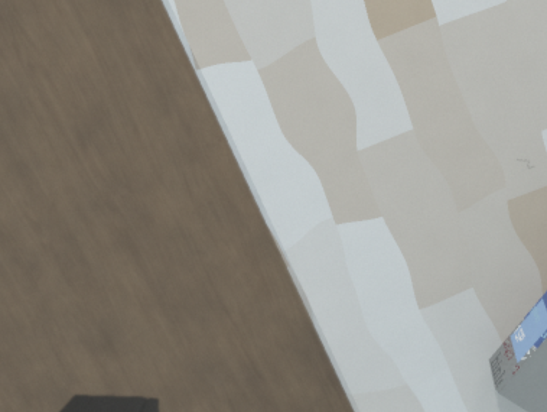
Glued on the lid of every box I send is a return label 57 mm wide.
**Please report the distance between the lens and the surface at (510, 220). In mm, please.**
about 236 mm

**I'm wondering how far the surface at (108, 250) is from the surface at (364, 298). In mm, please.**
about 950 mm

